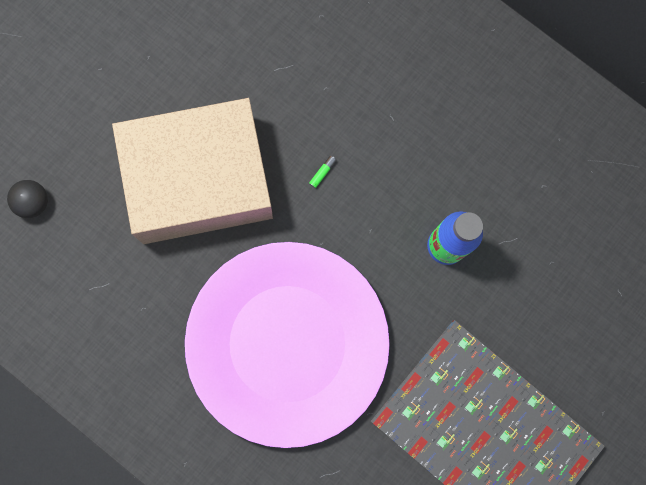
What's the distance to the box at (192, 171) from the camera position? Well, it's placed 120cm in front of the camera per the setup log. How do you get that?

Depth = 120.0 cm (your figure)
No estimate is needed, so the answer is 120.0 cm.
